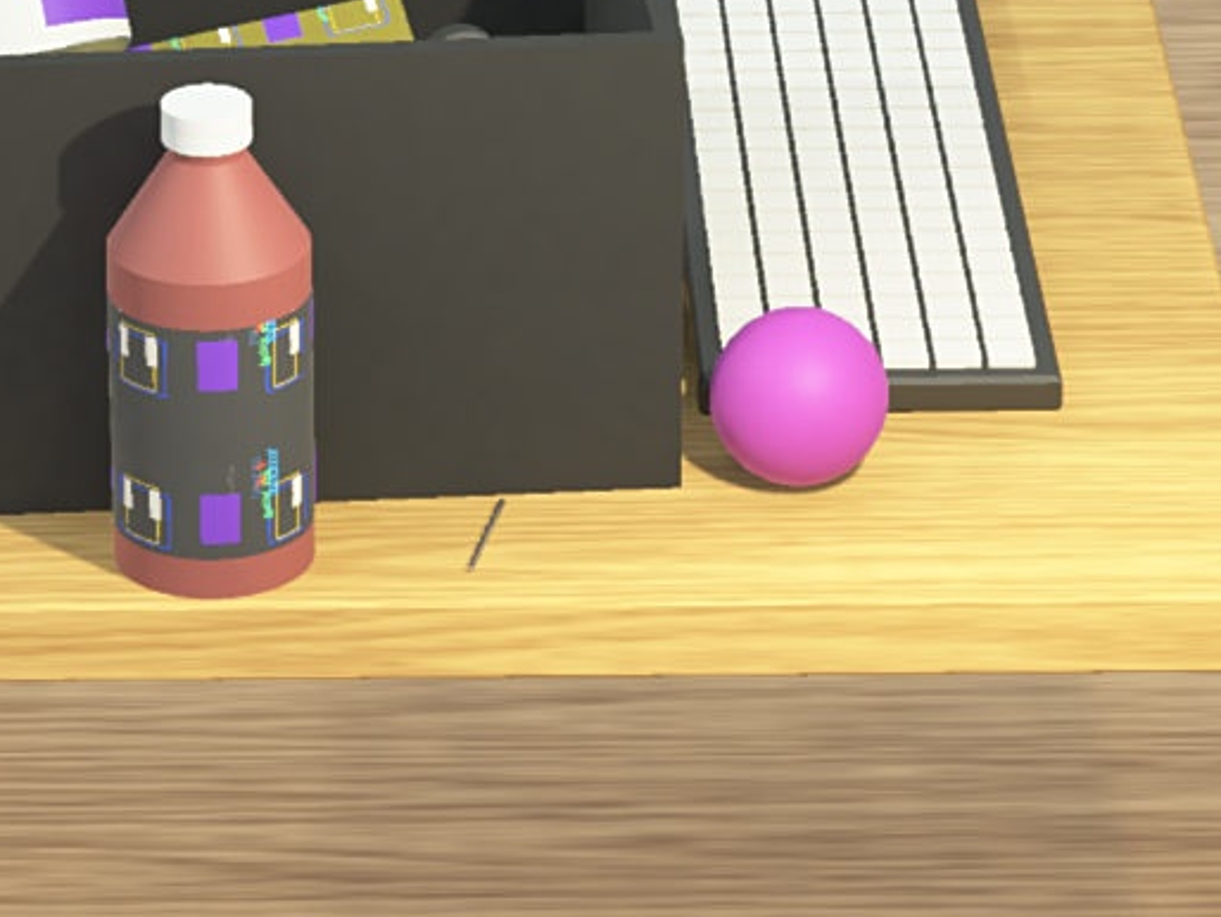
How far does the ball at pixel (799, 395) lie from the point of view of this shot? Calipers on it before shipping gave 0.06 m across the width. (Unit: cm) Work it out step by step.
Physical size ~ 6.0 cm, as given
Endpoints: (711, 395), (887, 395)
Size in pixels = 887 - 711 = 176 px
Focal length ~ 7280 px
Distance from the camera = focal length * physical size / size in pixels = 7280 * 6.0 / 176 = 248.2 cm
